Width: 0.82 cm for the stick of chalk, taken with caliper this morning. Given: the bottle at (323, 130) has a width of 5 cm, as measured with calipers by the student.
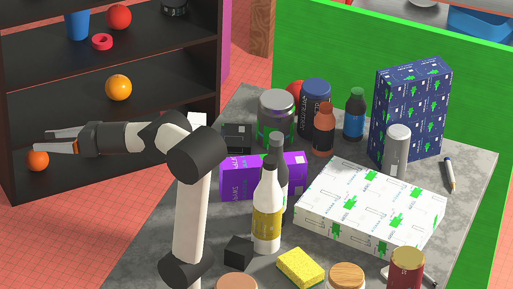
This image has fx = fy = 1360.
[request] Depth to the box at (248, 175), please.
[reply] It's 307 cm away.
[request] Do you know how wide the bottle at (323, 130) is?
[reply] According to the information above, 5 cm.
